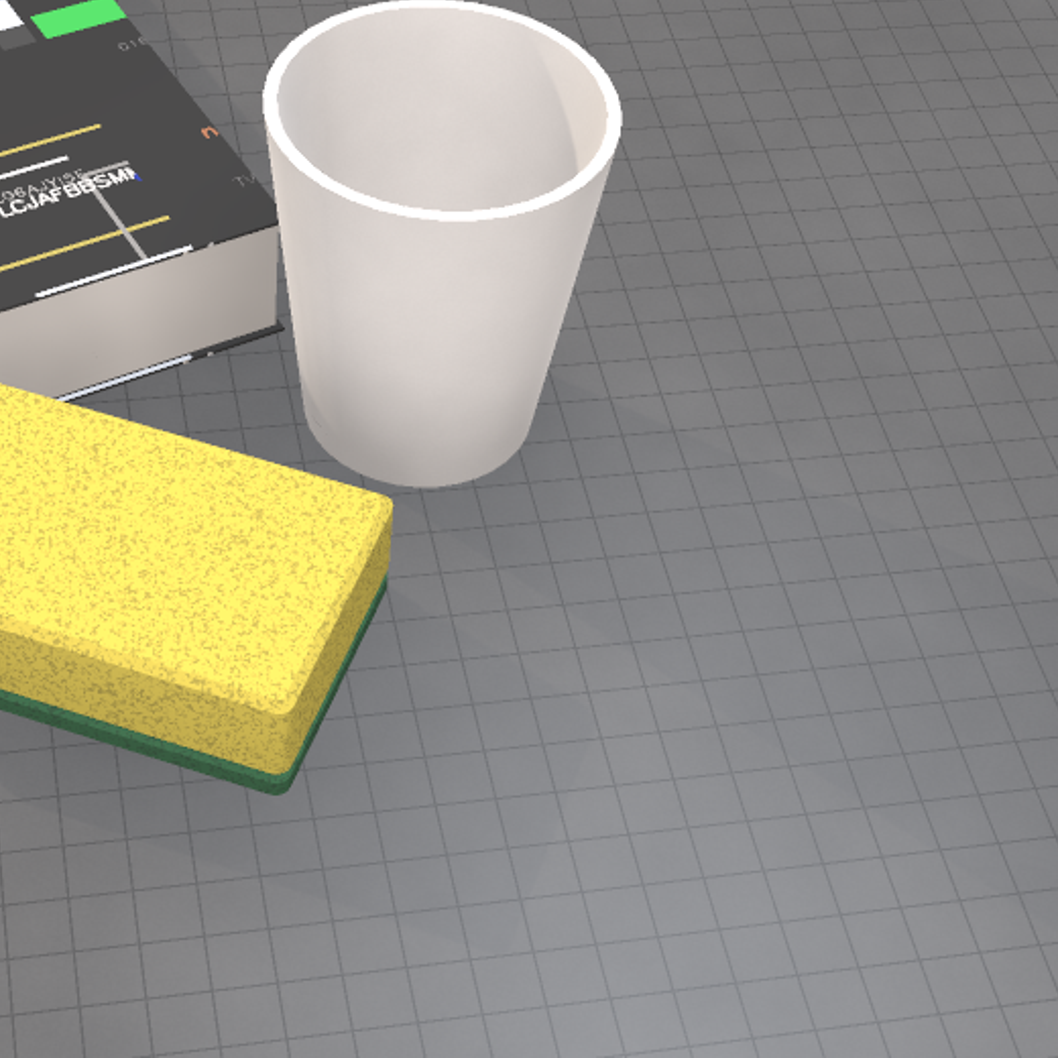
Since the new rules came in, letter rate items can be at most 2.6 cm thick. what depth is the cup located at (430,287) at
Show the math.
True size ~ 10.9 cm
Edge pixels: (427, 0), (491, 470)
Apparent size = sqrt((491 - 427)**2 + (470 - 0)**2) = 474 px
Focal length ~ 2760 px
Depth = focal length * true size / apparent size = 2760 * 10.9 / 474 = 63.5 cm
